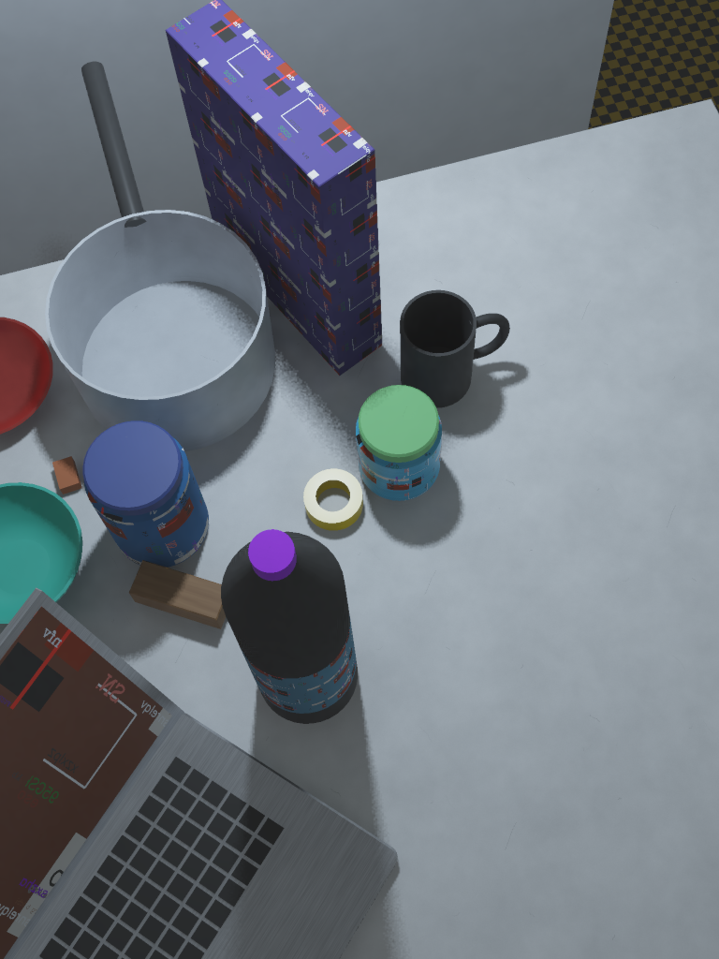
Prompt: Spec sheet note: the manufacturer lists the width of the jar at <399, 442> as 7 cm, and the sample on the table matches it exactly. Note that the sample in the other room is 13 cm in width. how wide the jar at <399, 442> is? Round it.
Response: 7 cm

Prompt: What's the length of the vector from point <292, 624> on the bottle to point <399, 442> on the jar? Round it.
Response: 26 cm

